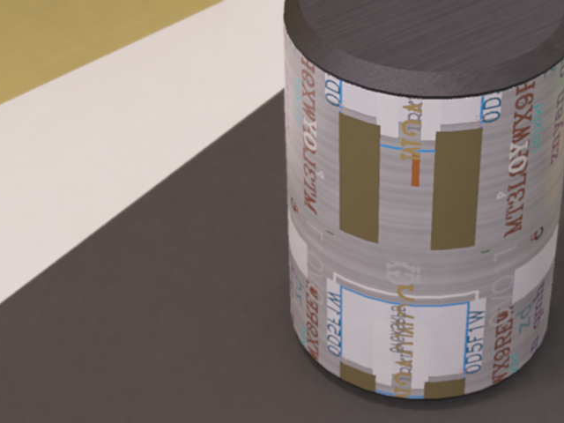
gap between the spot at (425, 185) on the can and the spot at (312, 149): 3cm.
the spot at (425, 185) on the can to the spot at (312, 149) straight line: 3cm
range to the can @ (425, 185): 38cm
